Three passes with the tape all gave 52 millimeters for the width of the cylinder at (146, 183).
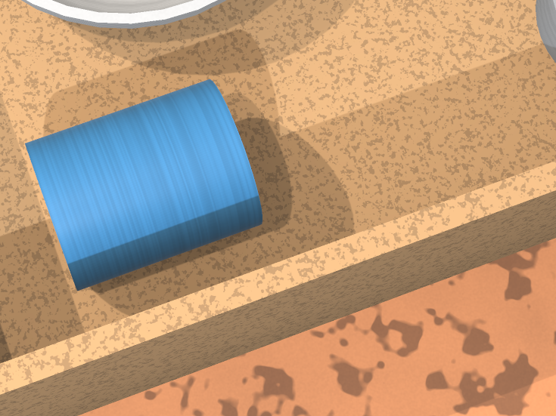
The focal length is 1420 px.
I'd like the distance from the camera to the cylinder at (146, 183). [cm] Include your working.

Real span ≈ 5.2 cm, as given
Opposite edges: (51, 217), (244, 149)
Span in pixels = √((244 - 51)² + (217 - 149)²) = 205 px
Depth = focal length × real span / span in pixels = 1420 × 5.2 / 205 = 36.0 cm
